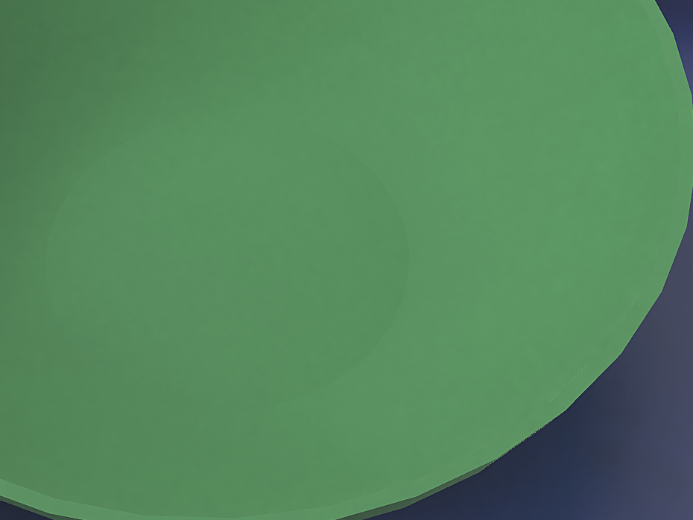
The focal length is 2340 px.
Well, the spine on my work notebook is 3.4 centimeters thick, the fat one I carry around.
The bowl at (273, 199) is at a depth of 50 centimeters.
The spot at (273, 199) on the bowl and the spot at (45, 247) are 4.9 centimeters apart.
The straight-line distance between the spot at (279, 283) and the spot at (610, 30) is 8.6 centimeters.
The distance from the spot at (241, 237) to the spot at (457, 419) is 7 centimeters.
